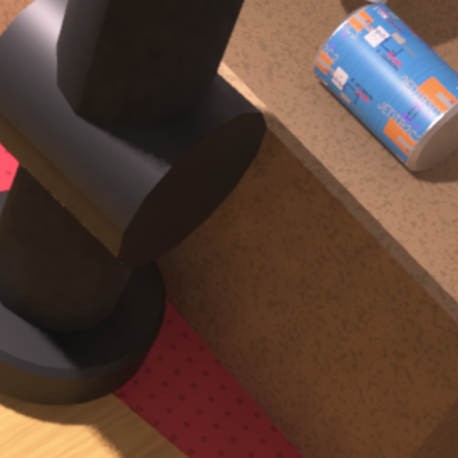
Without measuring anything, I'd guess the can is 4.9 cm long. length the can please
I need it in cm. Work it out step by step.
Distance ≈ 114.9 cm
Endpoints: (337, 24), (457, 145)
Apparent span = √((457 − 337)² + (145 − 24)²) = 170 px
Focal length ≈ 1580 px
Actual span = distance × apparent span / focal length = 114.9 × 170 / 1580 = 12.4 cm
